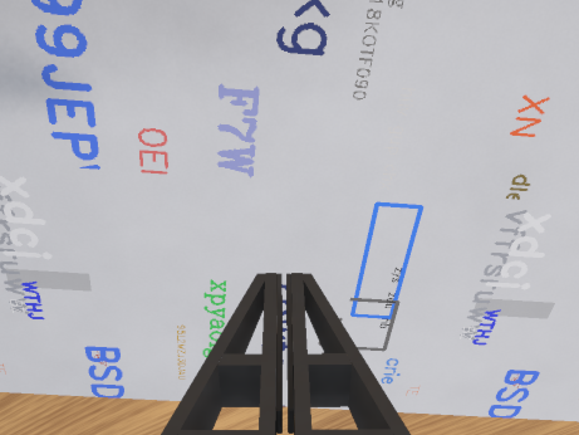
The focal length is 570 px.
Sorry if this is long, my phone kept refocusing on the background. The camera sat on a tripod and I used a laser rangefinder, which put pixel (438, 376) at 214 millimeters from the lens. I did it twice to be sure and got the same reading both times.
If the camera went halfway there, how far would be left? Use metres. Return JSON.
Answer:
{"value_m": 0.107}
